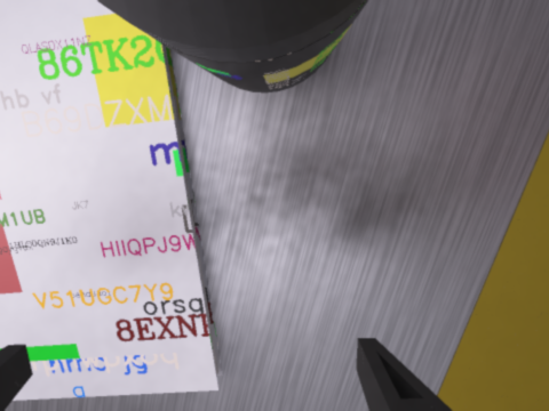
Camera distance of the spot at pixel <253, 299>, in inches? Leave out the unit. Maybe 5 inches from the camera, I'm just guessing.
6
